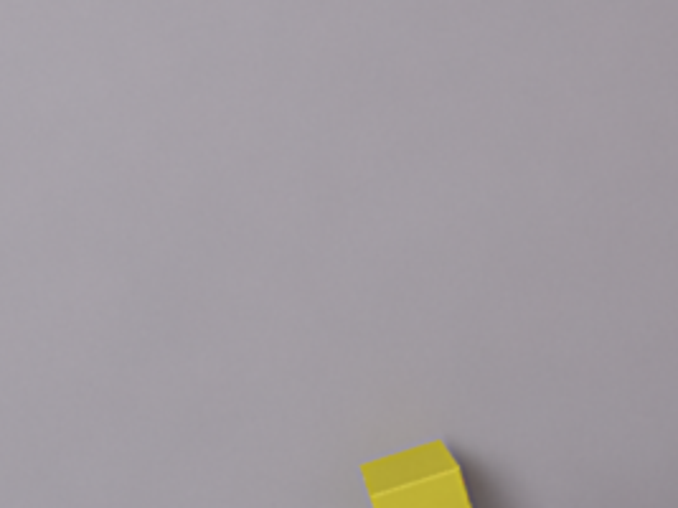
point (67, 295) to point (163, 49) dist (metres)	0.07
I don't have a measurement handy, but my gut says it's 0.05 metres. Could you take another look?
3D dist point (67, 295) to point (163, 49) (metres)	0.07
